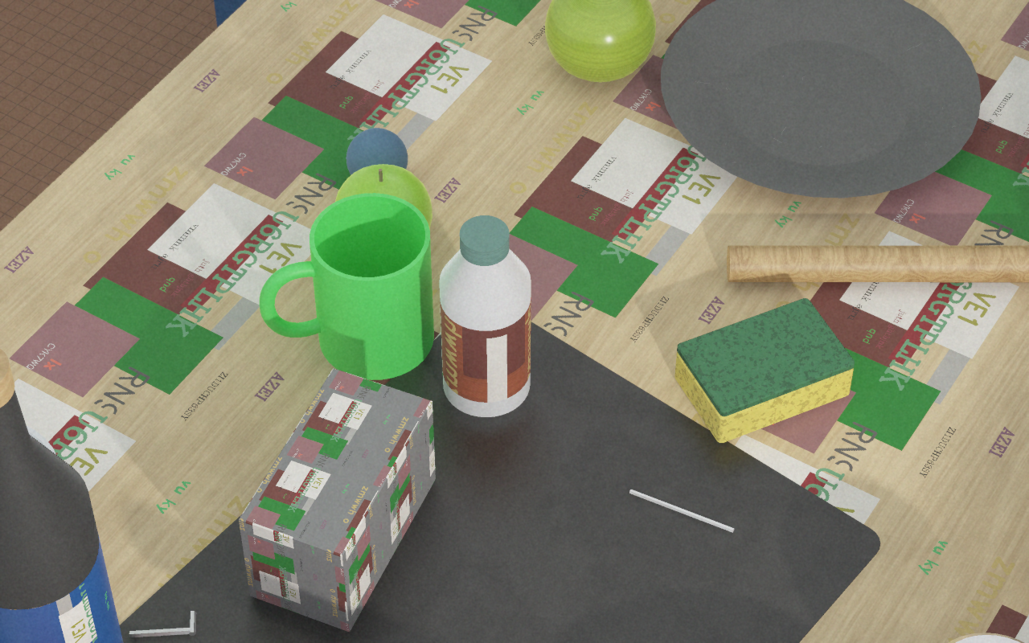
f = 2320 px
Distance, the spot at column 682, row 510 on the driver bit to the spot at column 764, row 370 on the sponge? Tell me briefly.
approx 0.11 m
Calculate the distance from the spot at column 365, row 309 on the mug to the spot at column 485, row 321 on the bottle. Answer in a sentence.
My estimate is 0.09 m.
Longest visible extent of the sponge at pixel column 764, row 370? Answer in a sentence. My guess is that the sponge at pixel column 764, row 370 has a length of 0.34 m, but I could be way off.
It's 0.1 m long.
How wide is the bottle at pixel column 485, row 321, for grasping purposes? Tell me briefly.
Around 0.06 m, I'd say.
